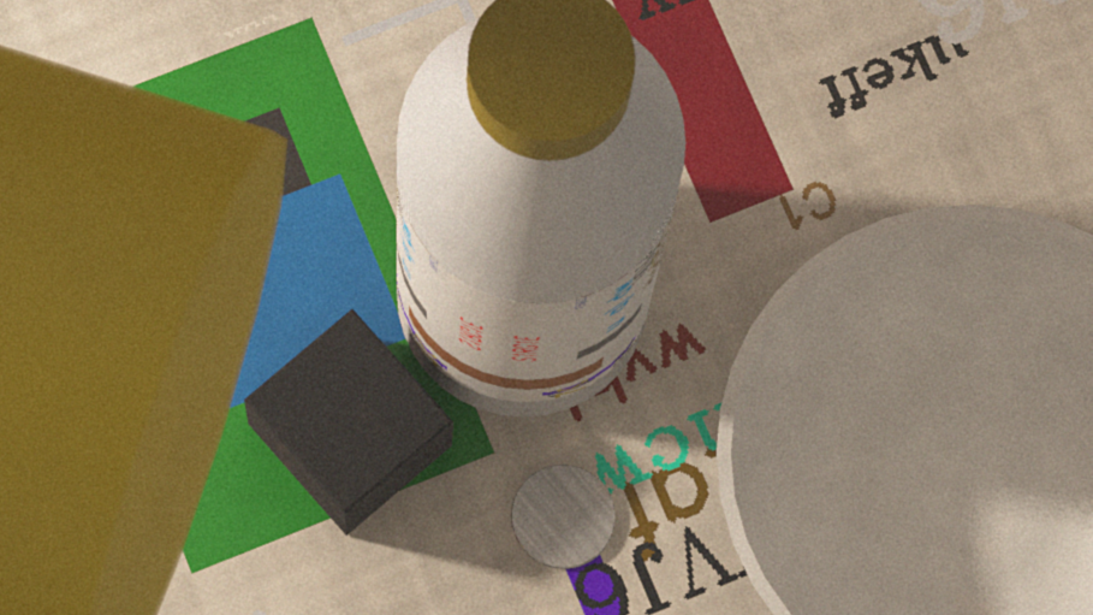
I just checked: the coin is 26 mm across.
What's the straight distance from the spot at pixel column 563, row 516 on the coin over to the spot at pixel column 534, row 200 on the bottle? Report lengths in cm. 16.7
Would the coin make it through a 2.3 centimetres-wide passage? no
